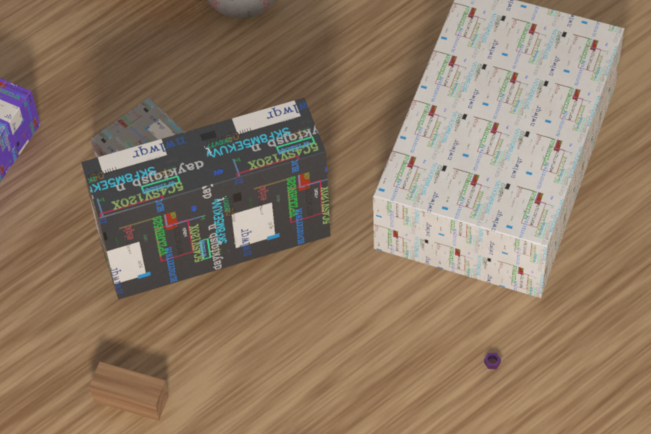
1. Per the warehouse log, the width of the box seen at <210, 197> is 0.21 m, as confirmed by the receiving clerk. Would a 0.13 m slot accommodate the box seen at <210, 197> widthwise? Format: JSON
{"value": false}
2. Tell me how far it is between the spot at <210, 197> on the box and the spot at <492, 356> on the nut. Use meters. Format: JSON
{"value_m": 0.29}
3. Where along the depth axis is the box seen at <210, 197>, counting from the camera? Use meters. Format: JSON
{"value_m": 1.77}
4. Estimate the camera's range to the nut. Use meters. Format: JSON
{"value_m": 1.81}
